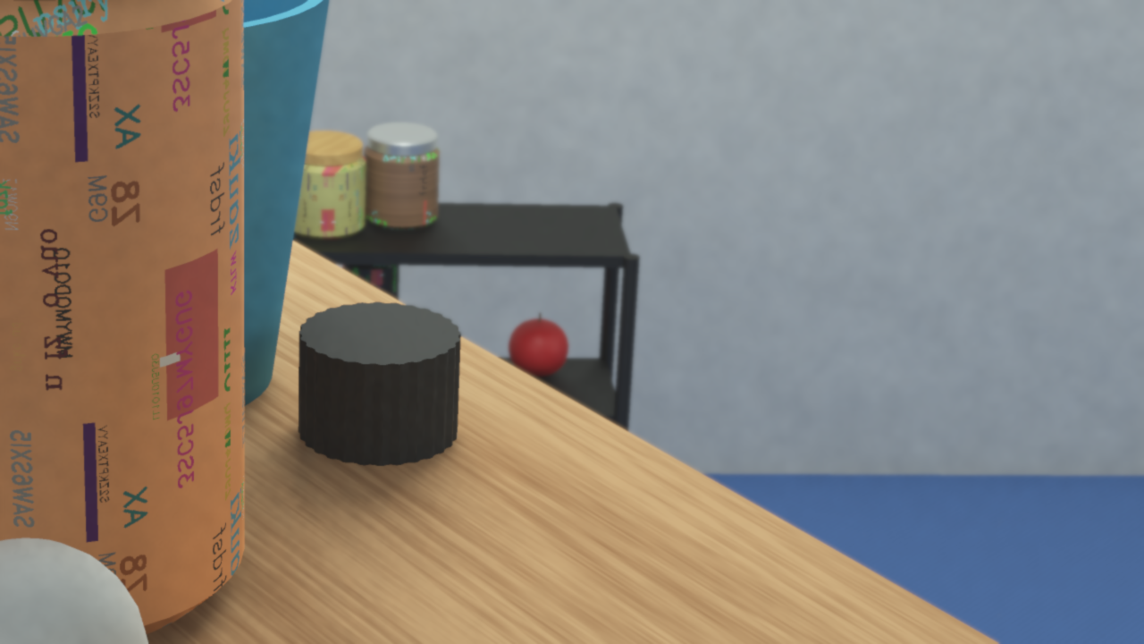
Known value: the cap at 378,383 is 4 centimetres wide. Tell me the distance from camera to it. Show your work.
True size = 4.0 cm (your figure)
Opposite edges: (298, 384), (458, 384)
Size in pixels = 458 − 298 = 160 px
Focal length ≈ 2450 px
Depth = focal length × true size ÷ size in pixels = 2450 × 4.0 ÷ 160 = 61.2 cm
